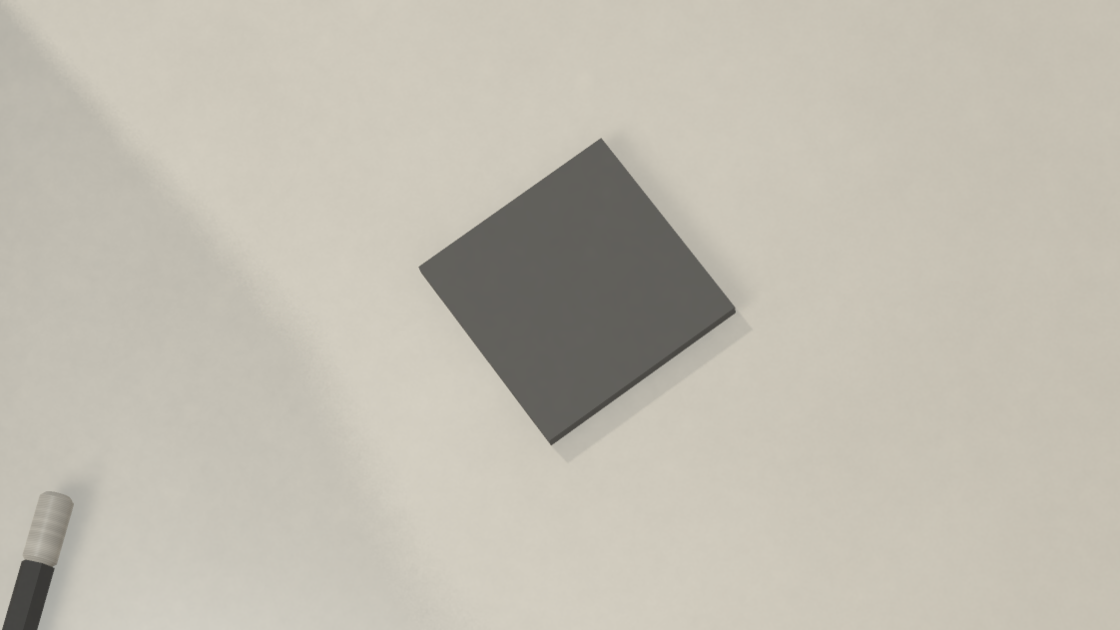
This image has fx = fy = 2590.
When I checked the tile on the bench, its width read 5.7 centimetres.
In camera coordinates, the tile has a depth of 64.4 centimetres.
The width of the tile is 5.7 centimetres.
